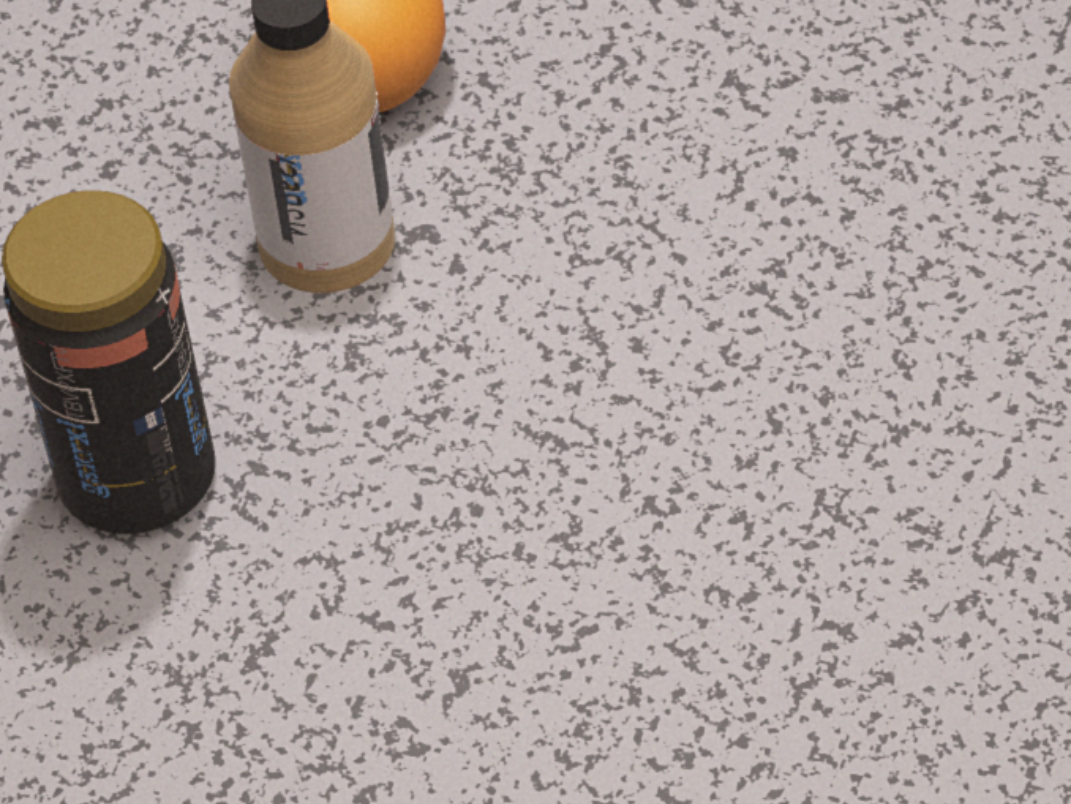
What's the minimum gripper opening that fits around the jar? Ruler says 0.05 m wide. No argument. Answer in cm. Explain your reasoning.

Physical span = 5.0 cm, as given
Answer: 5.0 cm
